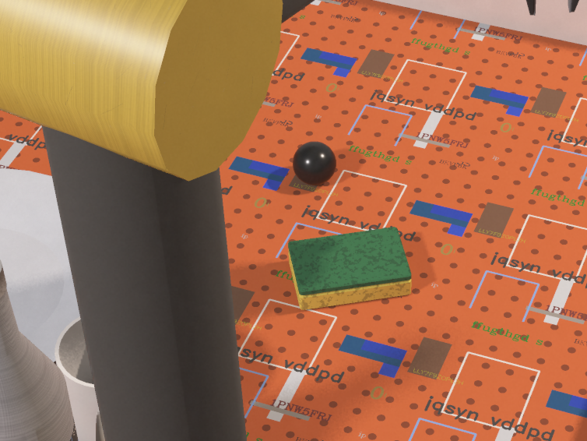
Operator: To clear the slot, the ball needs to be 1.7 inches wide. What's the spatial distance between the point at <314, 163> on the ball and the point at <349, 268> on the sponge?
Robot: about 5.1 inches
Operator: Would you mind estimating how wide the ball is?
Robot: about 1.5 inches
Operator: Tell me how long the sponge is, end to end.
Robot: about 3.9 inches
